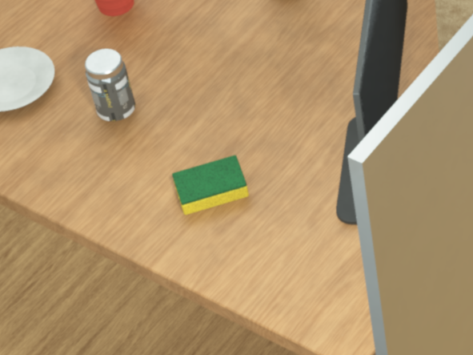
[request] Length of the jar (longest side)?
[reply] 0.4 ft or so.
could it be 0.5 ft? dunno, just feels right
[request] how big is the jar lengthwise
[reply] I make the jar about 0.4 ft.
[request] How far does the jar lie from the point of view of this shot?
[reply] 8.3 ft, roughly.
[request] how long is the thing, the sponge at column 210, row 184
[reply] It's about 0.3 ft long.
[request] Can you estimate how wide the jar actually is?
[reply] 0.2 ft
